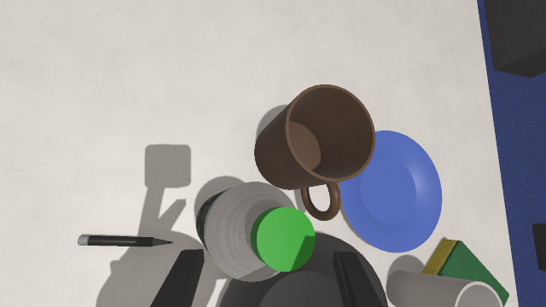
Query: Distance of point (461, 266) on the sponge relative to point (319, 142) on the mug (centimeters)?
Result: 24.7
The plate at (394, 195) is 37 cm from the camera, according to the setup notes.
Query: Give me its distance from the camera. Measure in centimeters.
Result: 37
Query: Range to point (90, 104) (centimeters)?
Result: 28.7
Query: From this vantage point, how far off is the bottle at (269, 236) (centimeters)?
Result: 12.7
